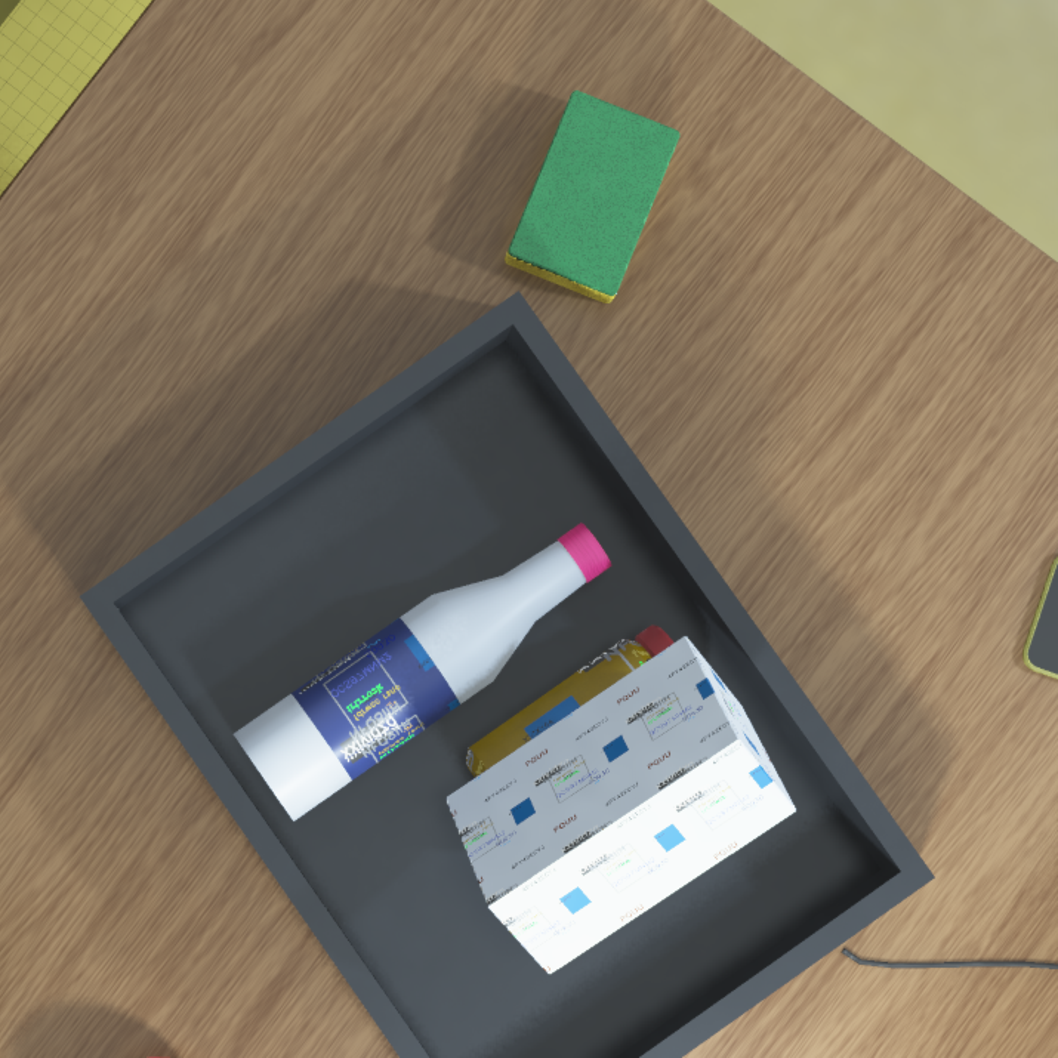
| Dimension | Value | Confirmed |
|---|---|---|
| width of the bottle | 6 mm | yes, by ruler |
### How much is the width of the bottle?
That 6 mm doesn't fit this picture. I'd estimate 6 cm.

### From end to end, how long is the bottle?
Roughly 23 cm.

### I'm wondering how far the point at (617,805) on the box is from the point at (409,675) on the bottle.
Roughly 17 cm.

